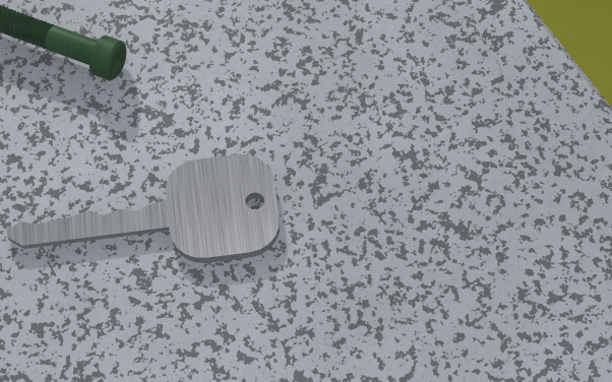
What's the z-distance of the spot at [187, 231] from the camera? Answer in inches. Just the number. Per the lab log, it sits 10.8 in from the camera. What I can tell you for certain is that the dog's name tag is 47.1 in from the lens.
10.8
